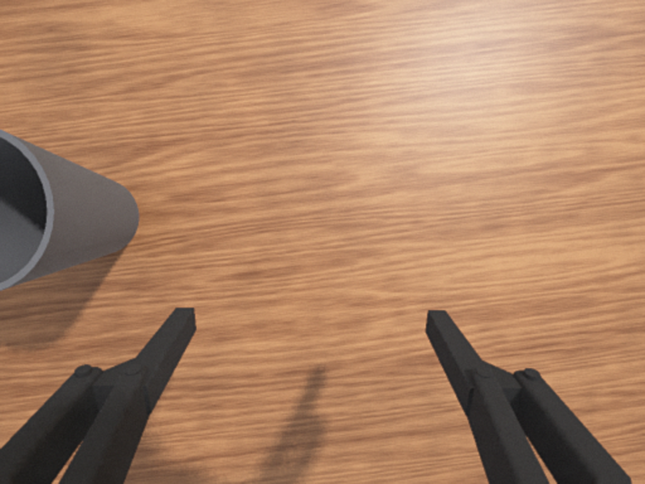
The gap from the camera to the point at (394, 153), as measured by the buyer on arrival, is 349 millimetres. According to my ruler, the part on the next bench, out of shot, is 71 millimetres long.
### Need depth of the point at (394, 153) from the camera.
349 millimetres

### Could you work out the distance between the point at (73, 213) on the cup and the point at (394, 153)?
253 millimetres

